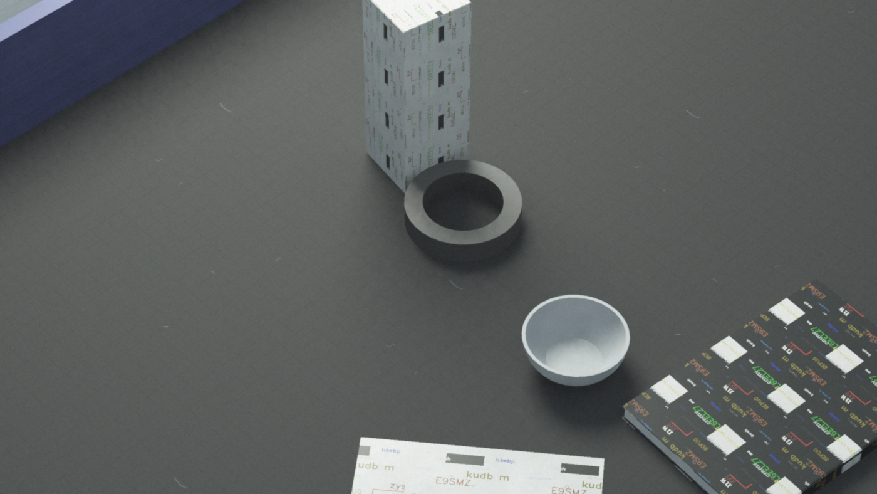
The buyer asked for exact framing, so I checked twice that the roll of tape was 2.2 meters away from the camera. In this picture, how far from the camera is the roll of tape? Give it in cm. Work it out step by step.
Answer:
Depth ≈ 220.0 cm, as given
There's nothing to calculate: the depth is 220.0 cm.
